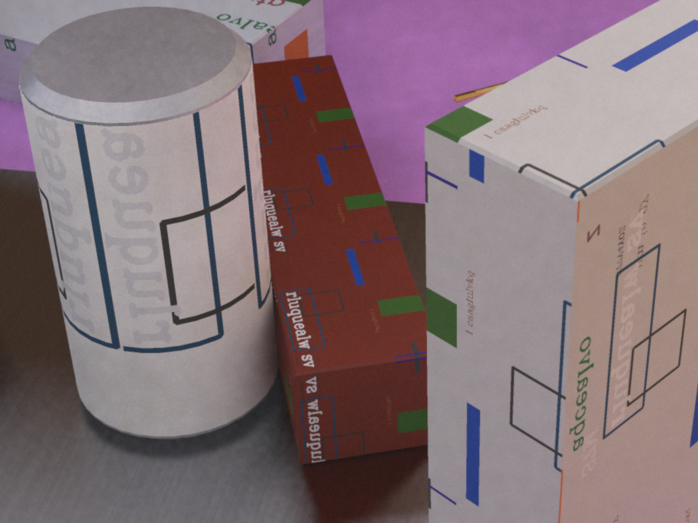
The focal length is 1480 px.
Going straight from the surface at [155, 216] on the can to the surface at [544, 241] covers 17.2 centimetres.
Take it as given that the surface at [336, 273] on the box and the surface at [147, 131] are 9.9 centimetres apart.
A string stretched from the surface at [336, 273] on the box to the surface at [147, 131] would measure 9.9 centimetres.
